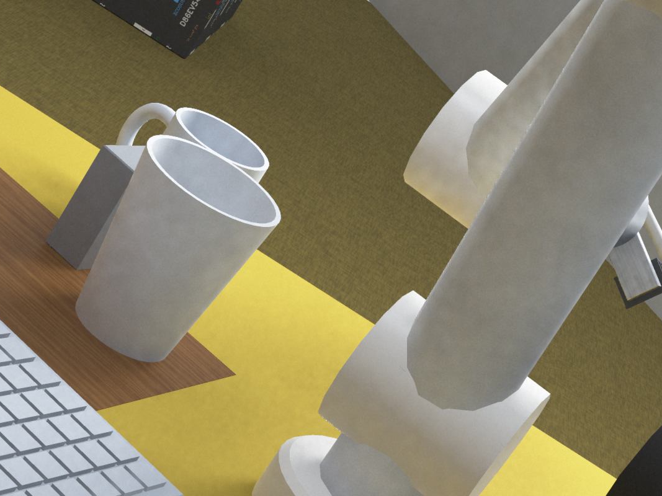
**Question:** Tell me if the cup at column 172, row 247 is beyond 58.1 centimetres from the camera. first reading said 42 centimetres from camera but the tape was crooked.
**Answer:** yes

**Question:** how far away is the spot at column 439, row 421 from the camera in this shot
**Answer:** 91.9 centimetres

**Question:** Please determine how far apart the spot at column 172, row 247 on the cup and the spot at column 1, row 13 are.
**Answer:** 269.1 centimetres

